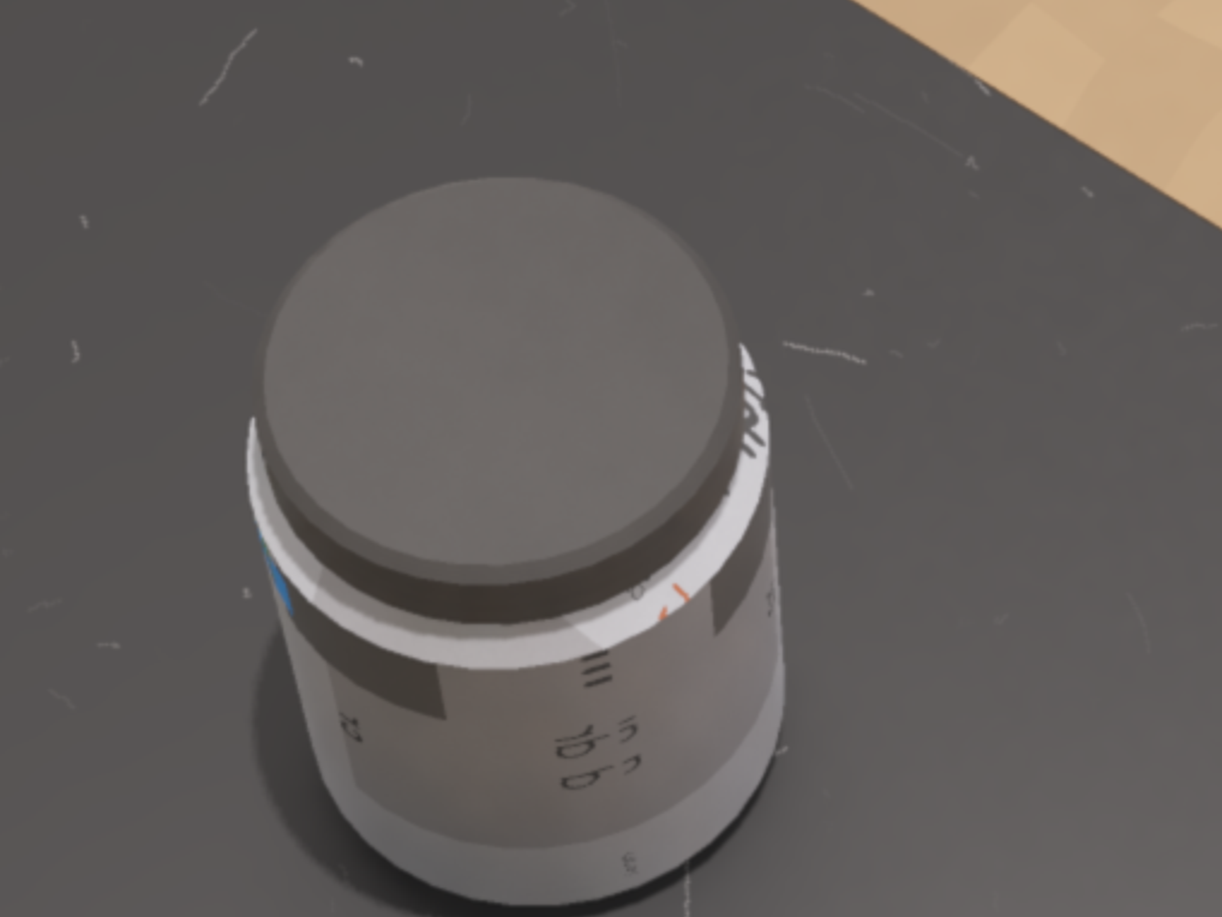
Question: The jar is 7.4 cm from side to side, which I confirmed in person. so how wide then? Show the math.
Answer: Physical span = 7.4 cm, as given
No estimate is needed, so the answer is 7.4 cm.
